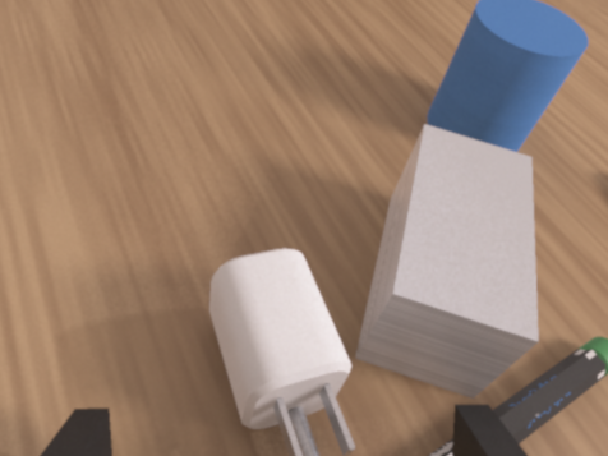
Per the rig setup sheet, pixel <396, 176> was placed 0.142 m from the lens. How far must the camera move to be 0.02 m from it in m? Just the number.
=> 0.122
